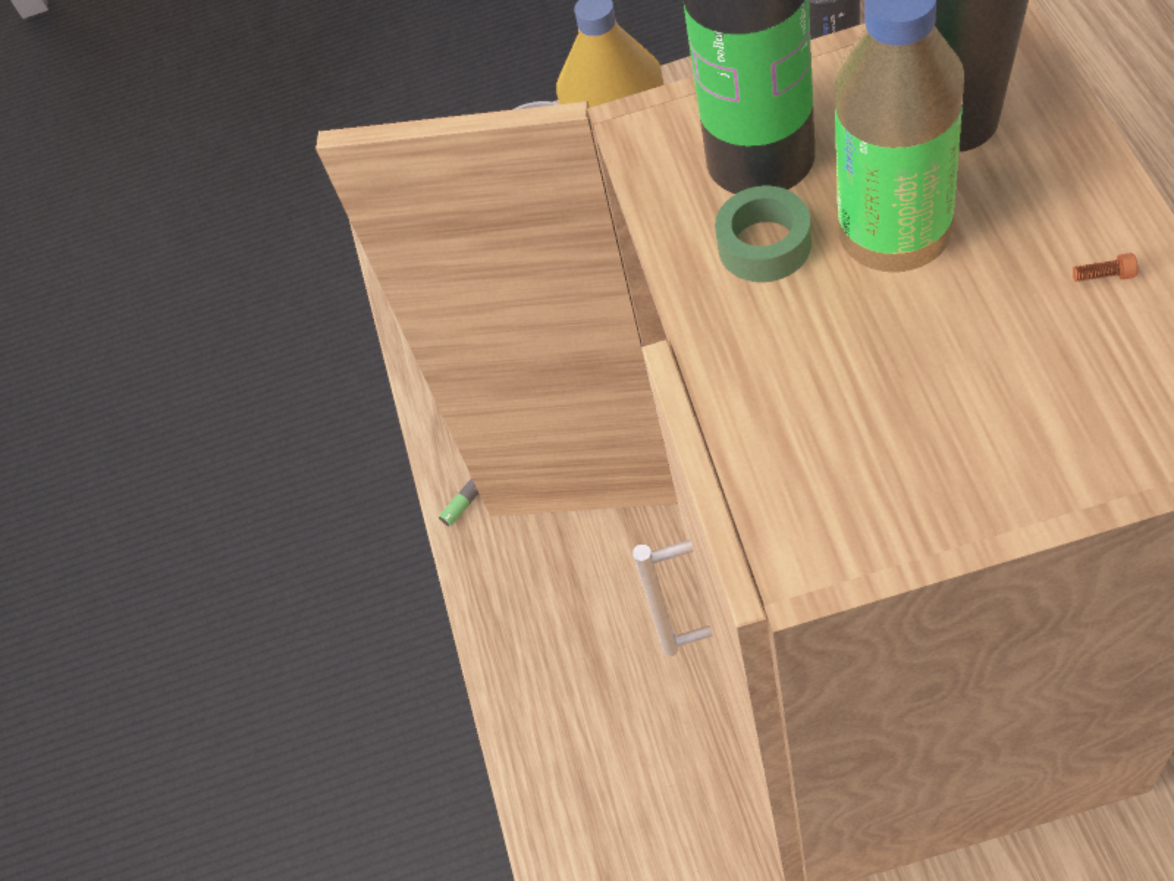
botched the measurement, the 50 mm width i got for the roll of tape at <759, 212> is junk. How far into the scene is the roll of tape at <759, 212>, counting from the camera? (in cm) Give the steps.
Physical size ≈ 4.8 cm
Edge pixels: (716, 234), (810, 234)
Apparent size = 810 - 716 = 94 px
Focal length ≈ 1400 px
Distance from the camera = focal length · physical size / apparent size = 1400 · 4.8 / 94 = 71.5 cm
